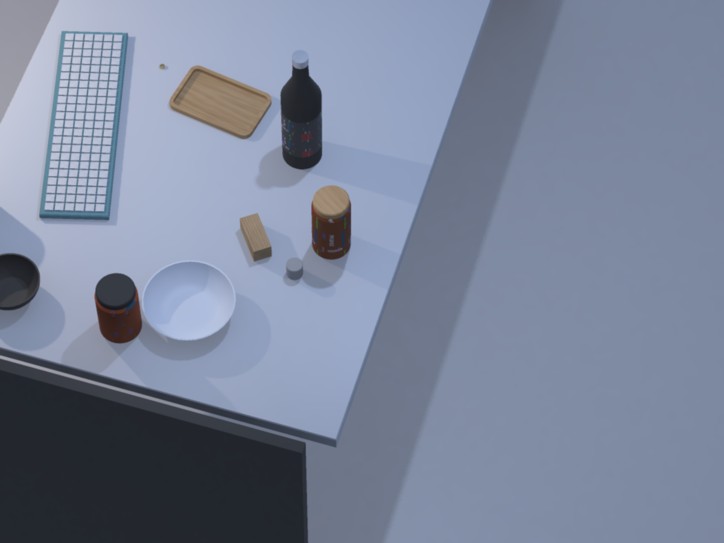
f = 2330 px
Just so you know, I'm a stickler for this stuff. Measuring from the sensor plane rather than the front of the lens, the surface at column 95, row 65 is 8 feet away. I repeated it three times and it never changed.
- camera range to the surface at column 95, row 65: 8 feet
